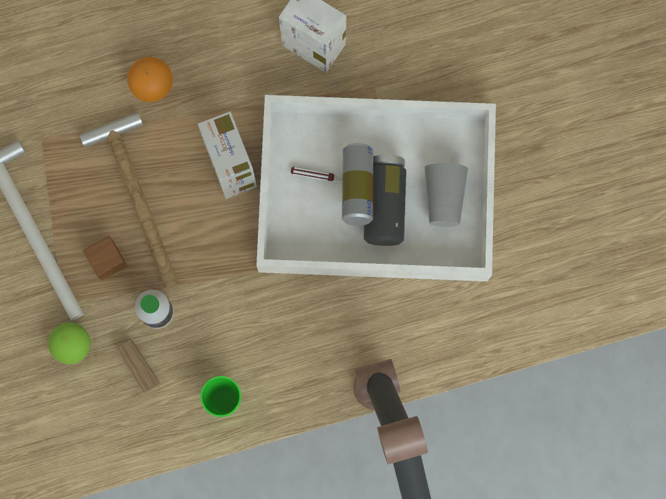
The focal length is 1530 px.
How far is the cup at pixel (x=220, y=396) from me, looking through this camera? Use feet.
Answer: 8.7 feet
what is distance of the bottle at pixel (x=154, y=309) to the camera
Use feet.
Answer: 8.4 feet
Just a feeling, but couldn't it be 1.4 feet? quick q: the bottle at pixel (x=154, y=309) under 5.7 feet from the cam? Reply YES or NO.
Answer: NO
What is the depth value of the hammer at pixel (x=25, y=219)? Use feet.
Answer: 8.8 feet
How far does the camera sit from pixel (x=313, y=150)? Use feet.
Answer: 8.9 feet
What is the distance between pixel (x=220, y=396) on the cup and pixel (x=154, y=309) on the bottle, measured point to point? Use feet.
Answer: 0.7 feet
